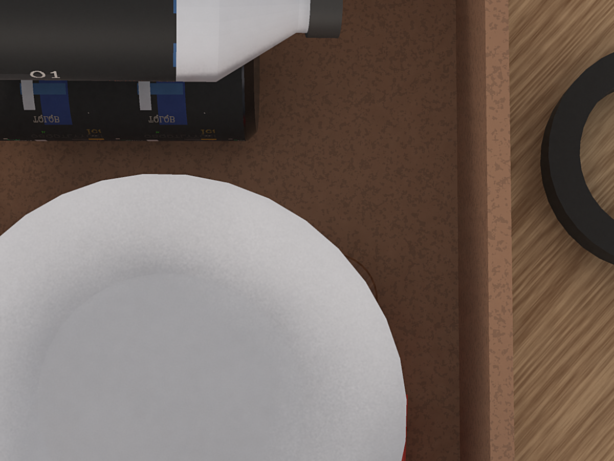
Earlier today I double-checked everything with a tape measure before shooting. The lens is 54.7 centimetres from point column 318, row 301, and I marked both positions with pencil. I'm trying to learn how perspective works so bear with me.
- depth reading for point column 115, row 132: 62 centimetres
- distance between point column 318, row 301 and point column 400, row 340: 11.4 centimetres
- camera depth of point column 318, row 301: 54.7 centimetres
